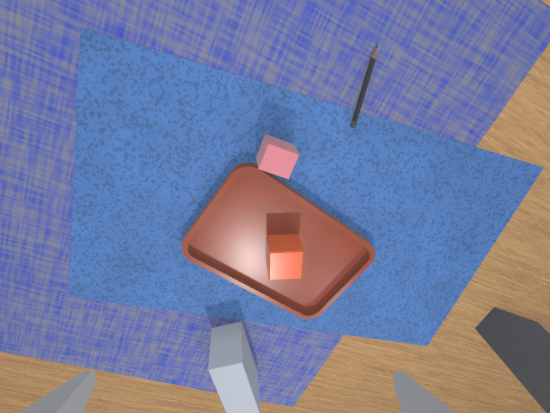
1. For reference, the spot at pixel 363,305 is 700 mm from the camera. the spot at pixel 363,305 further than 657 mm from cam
Yes.
